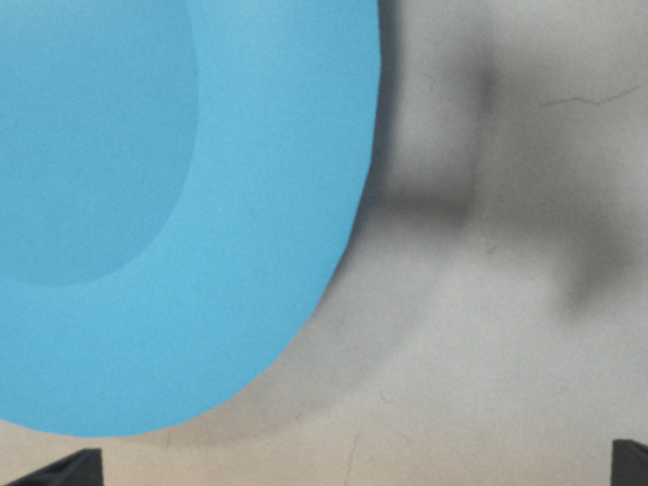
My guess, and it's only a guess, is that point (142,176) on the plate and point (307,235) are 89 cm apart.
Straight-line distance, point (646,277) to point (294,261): 9 cm.
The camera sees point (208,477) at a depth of 19 cm.
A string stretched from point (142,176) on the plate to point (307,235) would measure 6 cm.
